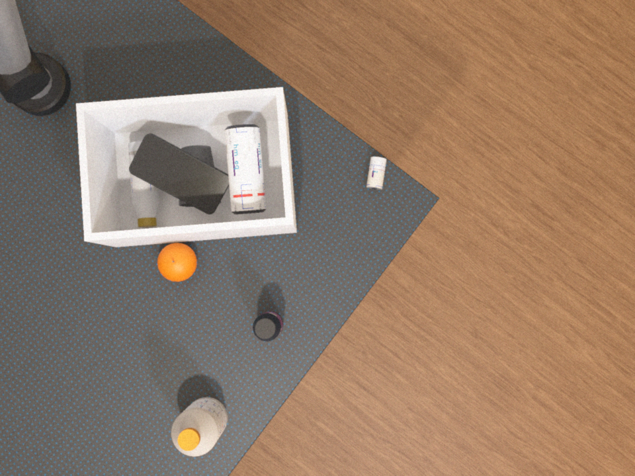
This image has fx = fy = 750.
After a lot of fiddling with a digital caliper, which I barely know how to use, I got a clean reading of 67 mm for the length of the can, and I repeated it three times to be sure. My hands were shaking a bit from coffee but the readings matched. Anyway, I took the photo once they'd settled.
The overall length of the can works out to 67 mm.
